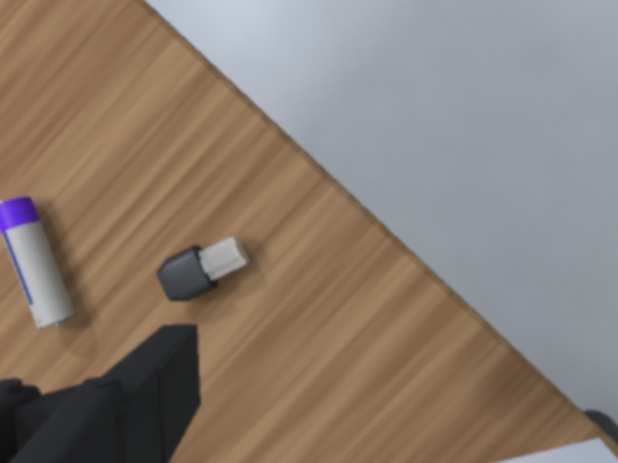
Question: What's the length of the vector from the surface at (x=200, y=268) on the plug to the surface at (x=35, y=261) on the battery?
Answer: approximately 6.3 centimeters

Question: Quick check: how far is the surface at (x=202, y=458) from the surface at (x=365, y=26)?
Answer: approximately 91.8 centimeters

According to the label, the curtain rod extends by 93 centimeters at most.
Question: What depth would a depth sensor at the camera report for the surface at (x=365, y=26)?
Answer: approximately 104.9 centimeters

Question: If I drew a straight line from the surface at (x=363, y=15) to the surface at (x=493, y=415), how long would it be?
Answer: approximately 92.1 centimeters

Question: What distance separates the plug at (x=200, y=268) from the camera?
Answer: approximately 23.7 centimeters

